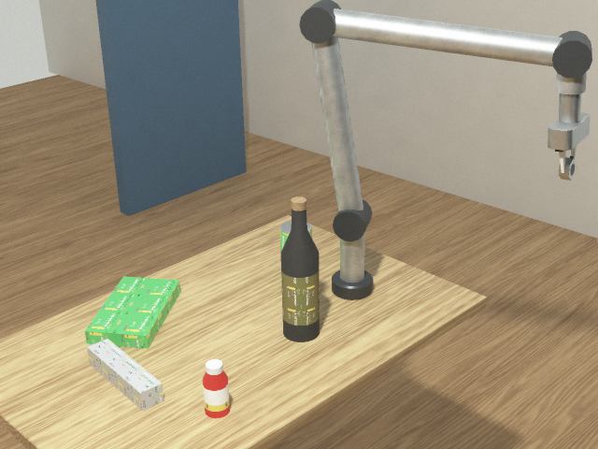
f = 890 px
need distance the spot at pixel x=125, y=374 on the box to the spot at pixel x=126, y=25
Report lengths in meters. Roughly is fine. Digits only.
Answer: 2.6
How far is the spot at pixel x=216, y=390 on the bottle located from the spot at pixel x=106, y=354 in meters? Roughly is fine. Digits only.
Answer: 0.3
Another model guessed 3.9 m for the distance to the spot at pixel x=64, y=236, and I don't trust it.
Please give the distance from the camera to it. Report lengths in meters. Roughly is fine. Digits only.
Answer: 4.1
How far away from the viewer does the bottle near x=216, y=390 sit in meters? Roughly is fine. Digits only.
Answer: 1.6
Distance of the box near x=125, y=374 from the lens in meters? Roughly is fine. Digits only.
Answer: 1.7
